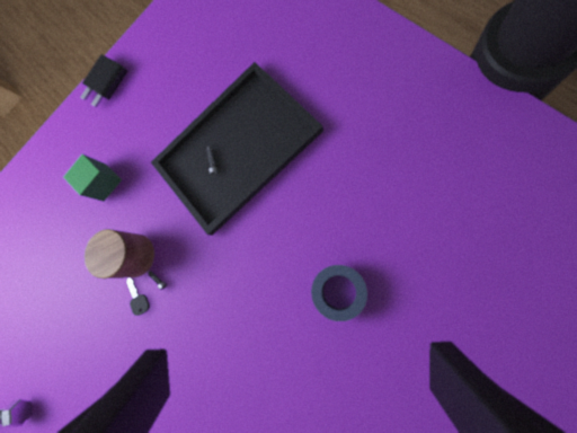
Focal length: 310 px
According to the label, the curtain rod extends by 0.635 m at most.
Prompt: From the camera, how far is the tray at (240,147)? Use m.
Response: ~0.356 m.

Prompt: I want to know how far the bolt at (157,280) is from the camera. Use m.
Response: ~0.347 m.

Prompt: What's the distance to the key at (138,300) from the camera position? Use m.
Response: ~0.352 m.

